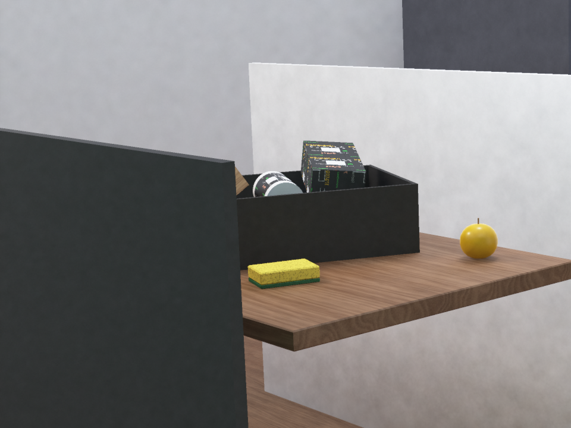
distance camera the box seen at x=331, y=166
2.24m
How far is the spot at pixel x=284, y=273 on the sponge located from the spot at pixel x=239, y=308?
0.34m
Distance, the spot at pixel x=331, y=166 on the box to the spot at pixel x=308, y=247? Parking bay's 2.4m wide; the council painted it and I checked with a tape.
0.15m
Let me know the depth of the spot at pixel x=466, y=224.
2.8m
